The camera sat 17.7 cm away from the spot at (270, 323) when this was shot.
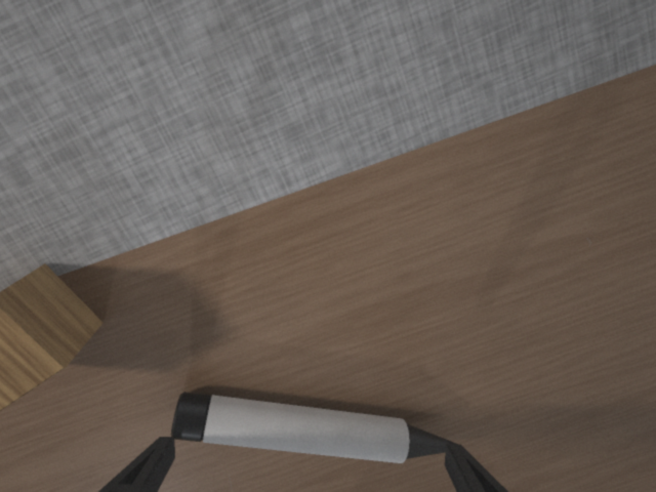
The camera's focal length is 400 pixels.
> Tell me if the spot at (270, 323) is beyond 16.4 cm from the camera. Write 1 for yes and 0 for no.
1
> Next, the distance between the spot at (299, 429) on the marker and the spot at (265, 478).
5 cm.
